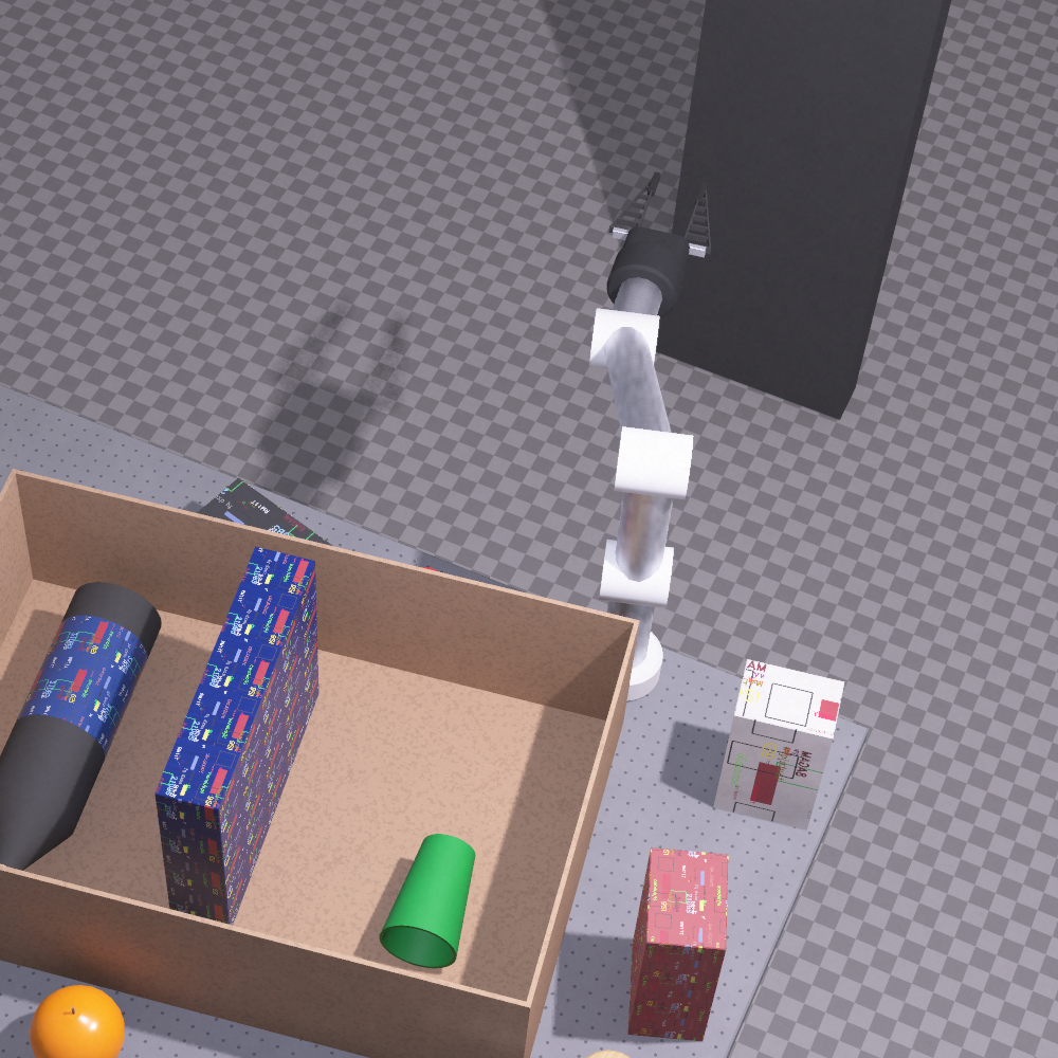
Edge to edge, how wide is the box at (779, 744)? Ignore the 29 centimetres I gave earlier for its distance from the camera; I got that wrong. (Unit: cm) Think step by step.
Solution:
Depth ≈ 225.7 cm
Edge pixels: (730, 733), (827, 756)
Span in pixels = √((827 - 730)² + (756 - 733)²) = 100 px
Focal length ≈ 2520 px
Physical span = depth × span in pixels / focal length = 225.7 × 100 / 2520 = 9.0 cm
